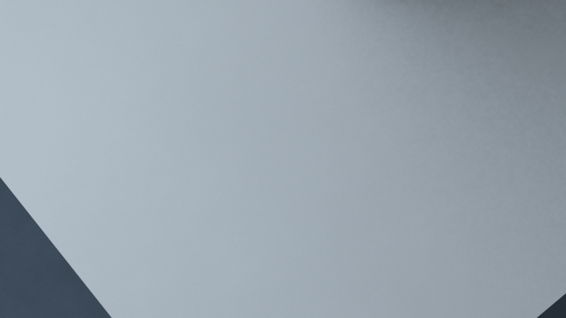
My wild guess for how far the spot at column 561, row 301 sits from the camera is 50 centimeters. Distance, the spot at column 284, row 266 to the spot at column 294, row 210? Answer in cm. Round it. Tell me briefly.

It's about 2 centimeters.

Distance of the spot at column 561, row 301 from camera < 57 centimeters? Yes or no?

no

